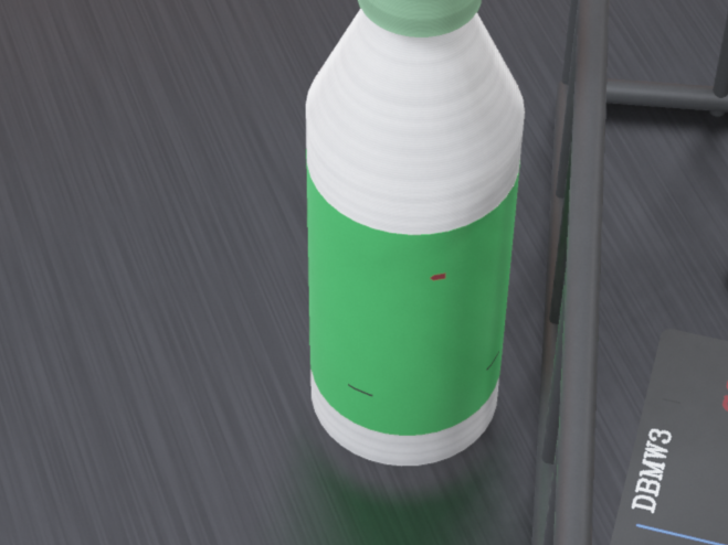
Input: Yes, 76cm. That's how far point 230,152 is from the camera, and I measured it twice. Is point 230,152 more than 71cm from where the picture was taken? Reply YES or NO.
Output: YES
